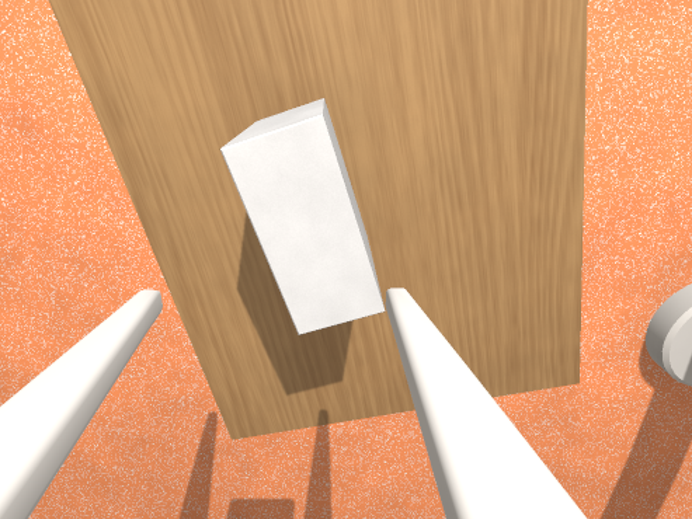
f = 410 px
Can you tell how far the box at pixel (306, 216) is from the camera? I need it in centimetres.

18 cm.

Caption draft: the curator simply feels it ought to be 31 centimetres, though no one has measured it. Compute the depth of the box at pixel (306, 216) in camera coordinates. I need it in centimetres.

18 cm.

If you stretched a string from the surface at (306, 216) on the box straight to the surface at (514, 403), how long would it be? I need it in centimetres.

28.3 cm.

